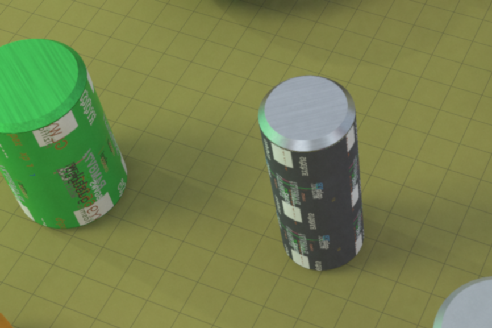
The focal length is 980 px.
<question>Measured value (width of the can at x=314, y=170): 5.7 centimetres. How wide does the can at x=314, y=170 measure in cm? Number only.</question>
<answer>5.7</answer>
